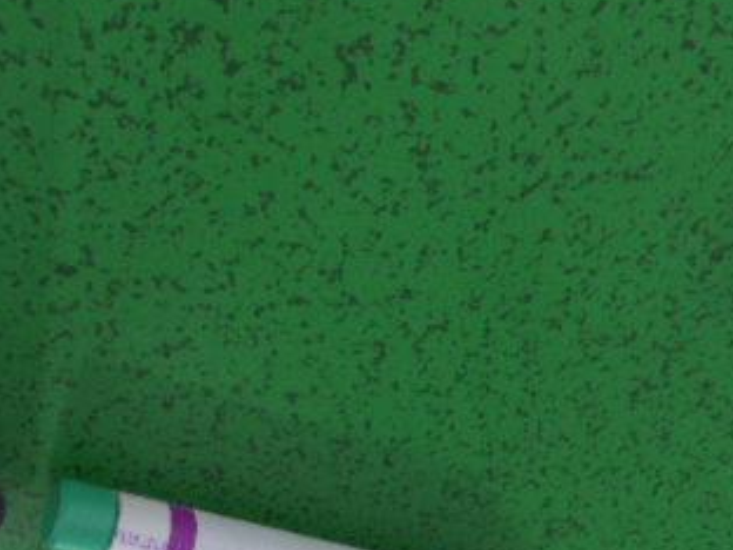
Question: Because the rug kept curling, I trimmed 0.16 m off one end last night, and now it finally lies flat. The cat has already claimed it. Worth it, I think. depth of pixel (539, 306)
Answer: 0.15 m

